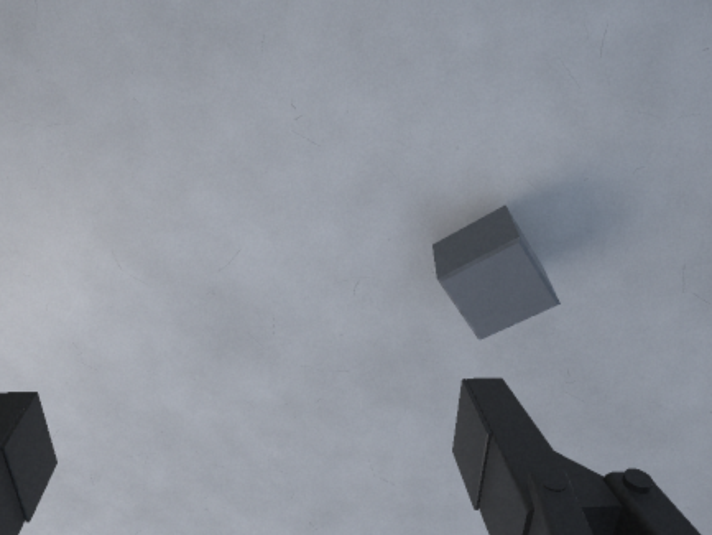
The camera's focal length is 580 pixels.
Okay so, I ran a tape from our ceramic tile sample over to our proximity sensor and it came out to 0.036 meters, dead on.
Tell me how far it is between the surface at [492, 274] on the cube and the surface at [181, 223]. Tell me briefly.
About 0.138 meters apart.
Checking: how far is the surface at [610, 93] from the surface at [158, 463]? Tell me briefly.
Looks like 0.301 meters.
